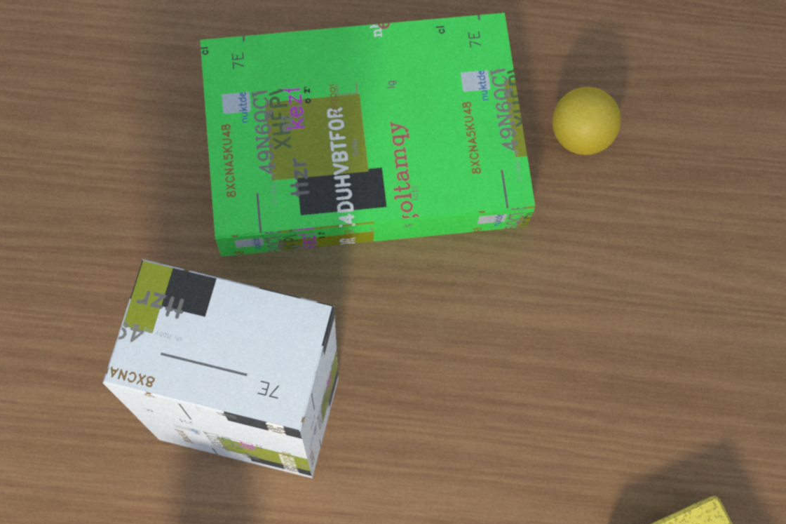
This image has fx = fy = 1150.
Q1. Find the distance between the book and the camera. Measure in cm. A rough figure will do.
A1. 72

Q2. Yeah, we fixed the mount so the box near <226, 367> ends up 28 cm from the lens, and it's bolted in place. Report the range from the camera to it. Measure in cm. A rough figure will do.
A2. 28

